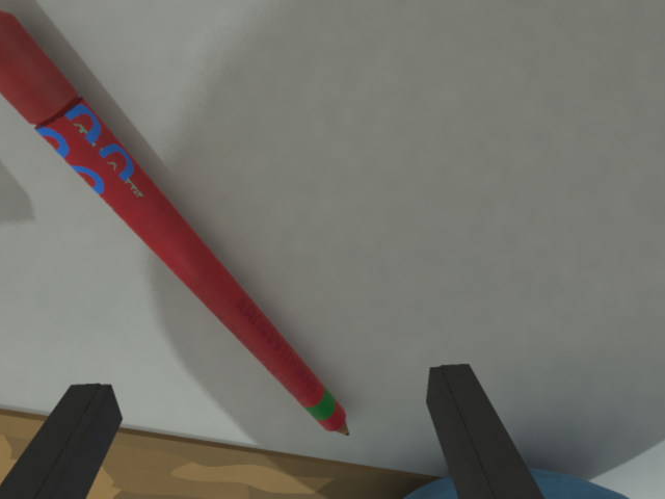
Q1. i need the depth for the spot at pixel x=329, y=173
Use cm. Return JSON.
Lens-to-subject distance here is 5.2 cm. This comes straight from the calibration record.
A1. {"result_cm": 5.2}

